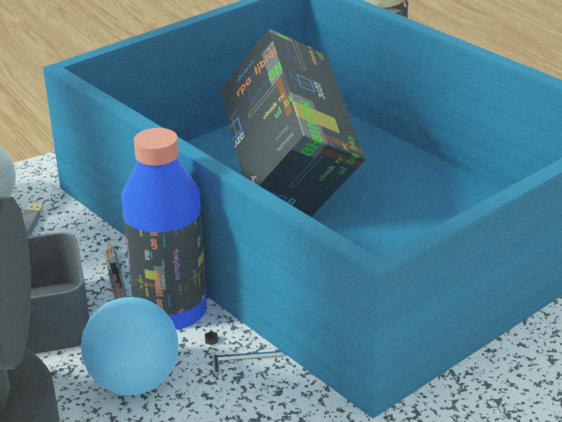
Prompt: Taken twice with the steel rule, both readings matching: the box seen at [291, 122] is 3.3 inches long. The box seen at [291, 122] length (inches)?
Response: 3.3 inches.

